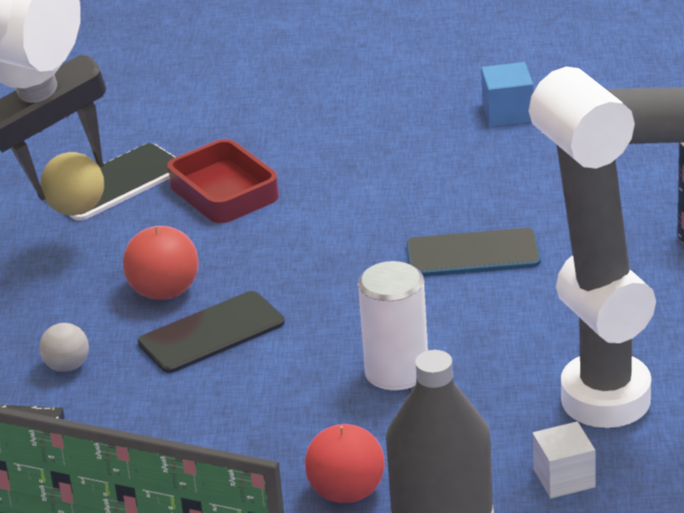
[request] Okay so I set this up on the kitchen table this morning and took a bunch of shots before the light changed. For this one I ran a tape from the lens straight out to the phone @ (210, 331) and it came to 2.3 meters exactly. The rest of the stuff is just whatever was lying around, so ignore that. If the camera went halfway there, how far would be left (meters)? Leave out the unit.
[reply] 1.15
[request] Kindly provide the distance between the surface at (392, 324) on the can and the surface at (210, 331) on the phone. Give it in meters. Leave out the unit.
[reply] 0.22
